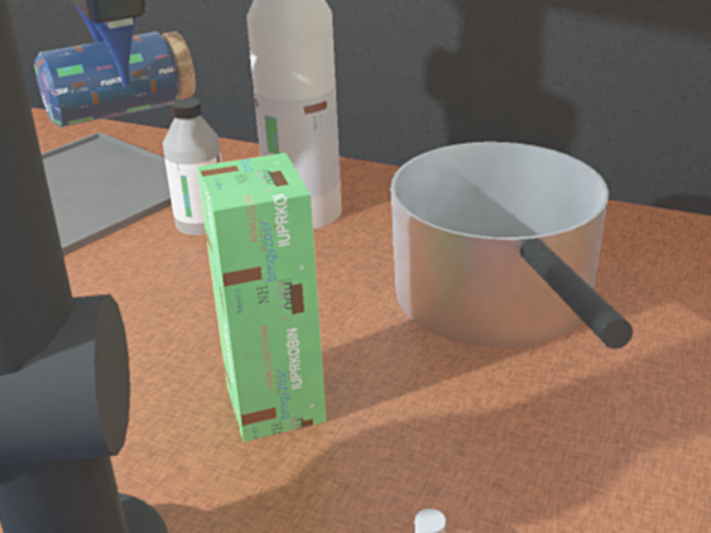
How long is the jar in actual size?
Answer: approx. 5.2 in
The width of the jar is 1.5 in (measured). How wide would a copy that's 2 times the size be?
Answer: 3 in
